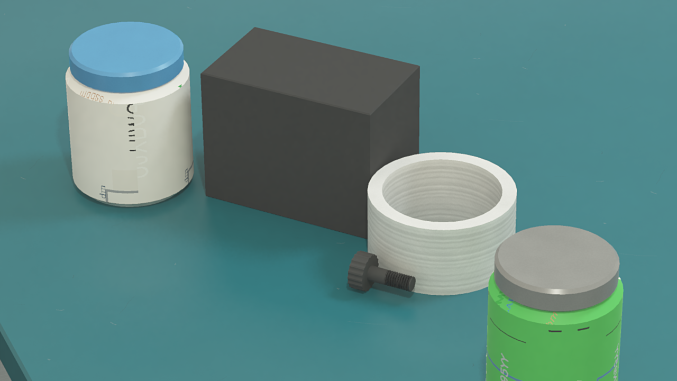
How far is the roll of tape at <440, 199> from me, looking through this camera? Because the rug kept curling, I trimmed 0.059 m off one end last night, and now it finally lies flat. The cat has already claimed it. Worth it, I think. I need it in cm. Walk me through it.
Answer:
True span ≈ 9.2 cm
Edges: (367, 223), (515, 223)
Span in pixels = 515 - 367 = 148 px
Focal length ≈ 2490 px
Distance from the camera = focal length · true span / span in pixels = 2490 · 9.2 / 148 = 154.8 cm
